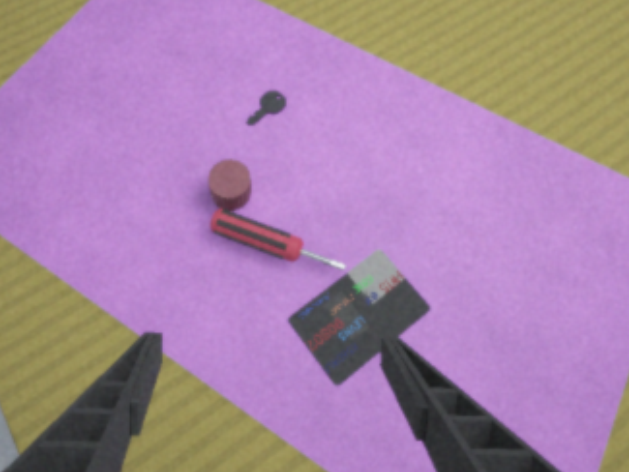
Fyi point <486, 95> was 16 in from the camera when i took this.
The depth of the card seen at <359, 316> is 13 in.
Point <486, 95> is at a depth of 16 in.
